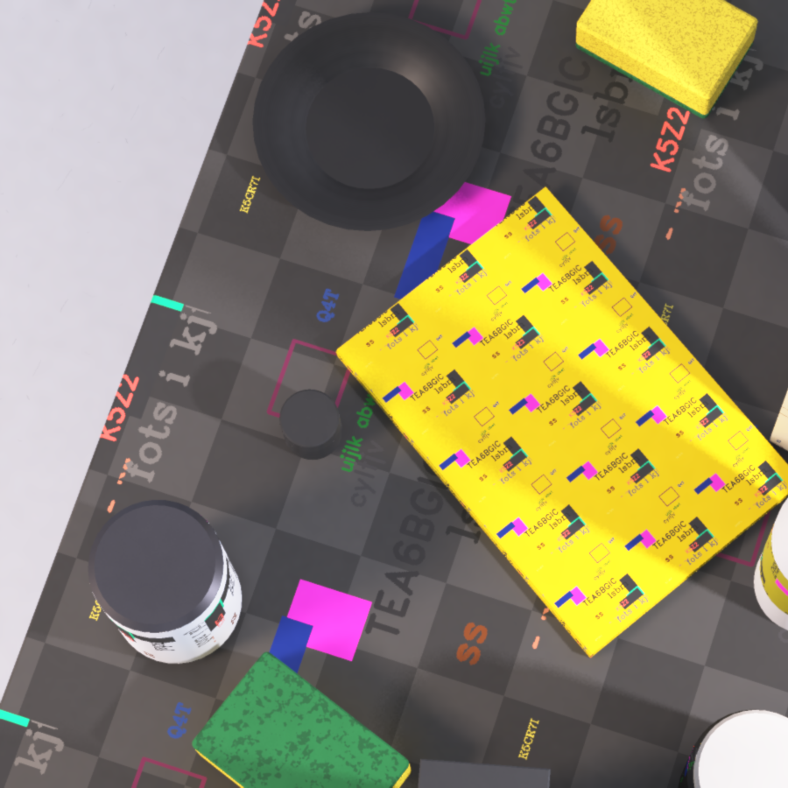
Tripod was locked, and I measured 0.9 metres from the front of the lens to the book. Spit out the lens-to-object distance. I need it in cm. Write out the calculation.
Distance from the camera = 90.0 cm (as stated)
No estimate is needed, so the answer is 90.0 cm.
